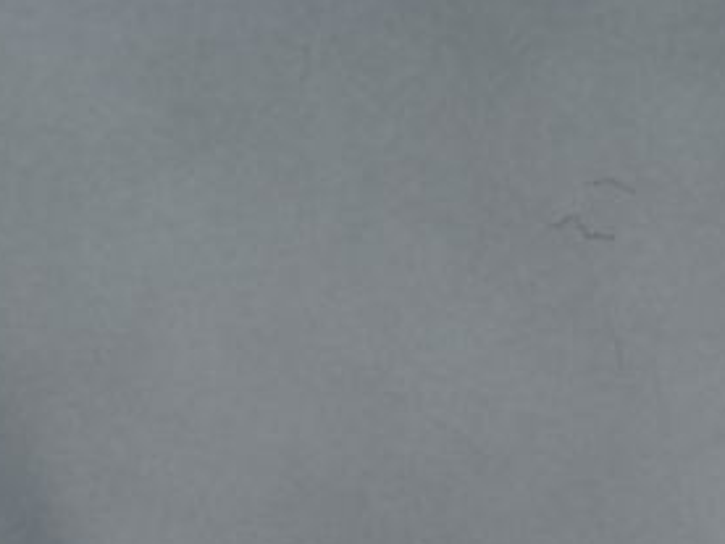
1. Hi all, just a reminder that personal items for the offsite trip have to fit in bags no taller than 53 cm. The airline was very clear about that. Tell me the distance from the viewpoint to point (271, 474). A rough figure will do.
12 cm
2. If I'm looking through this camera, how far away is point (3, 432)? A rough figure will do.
13 cm
